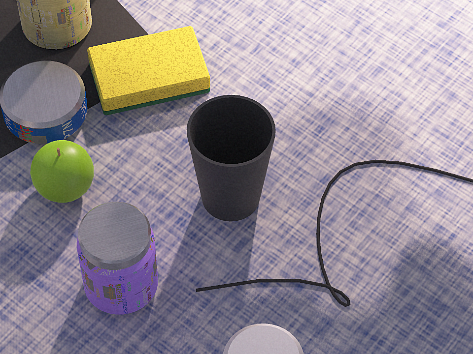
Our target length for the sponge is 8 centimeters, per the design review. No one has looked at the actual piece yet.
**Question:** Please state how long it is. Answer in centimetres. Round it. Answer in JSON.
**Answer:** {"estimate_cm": 11}

